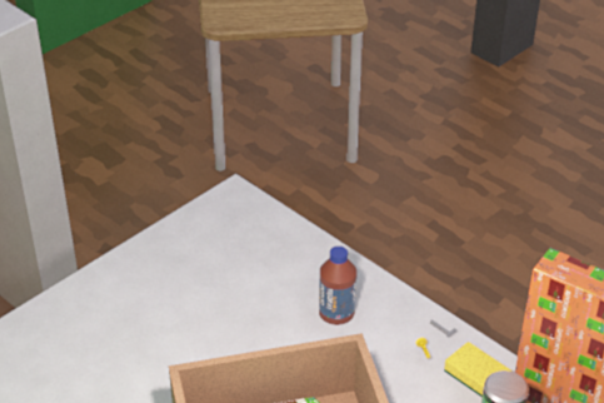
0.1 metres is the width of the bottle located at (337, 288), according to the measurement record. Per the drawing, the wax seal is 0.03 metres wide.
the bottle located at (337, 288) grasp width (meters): 0.1
